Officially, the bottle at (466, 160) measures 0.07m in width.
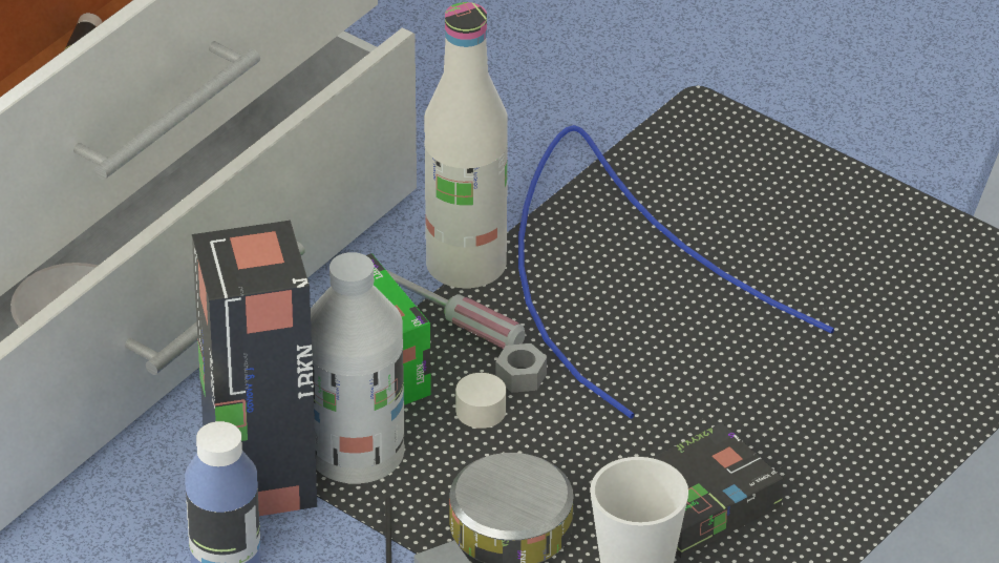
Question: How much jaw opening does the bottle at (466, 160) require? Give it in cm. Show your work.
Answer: Physical size ≈ 7.0 cm (your figure)
So the width is 7.0 cm.
